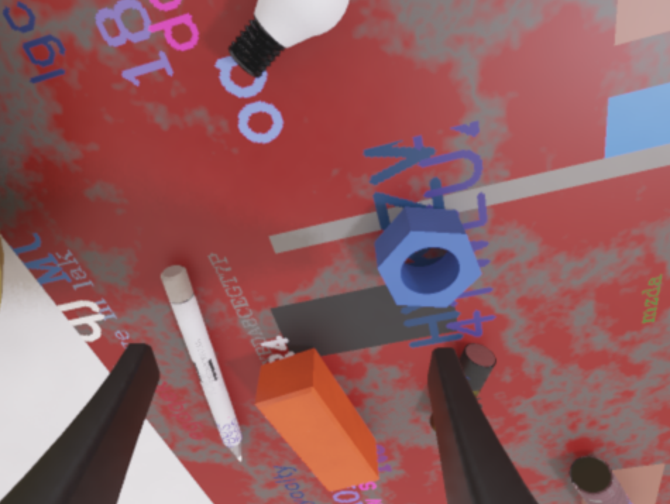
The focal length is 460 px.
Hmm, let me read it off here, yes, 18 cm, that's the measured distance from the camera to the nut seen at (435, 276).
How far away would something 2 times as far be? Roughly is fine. 36 cm
